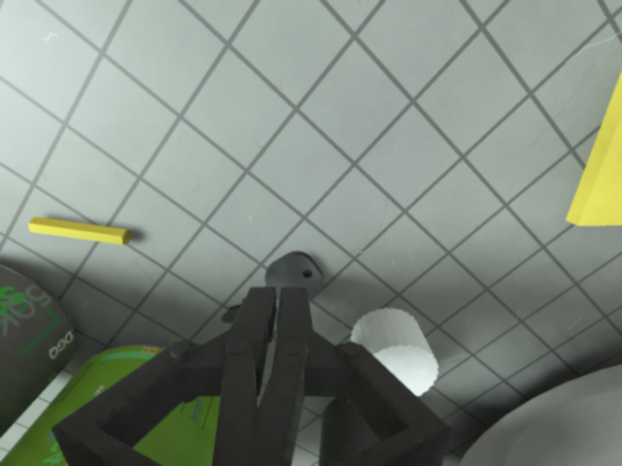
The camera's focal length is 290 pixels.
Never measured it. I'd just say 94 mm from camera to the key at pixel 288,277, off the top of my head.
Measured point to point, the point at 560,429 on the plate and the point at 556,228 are 124 mm apart.
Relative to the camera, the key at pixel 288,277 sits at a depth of 117 mm.
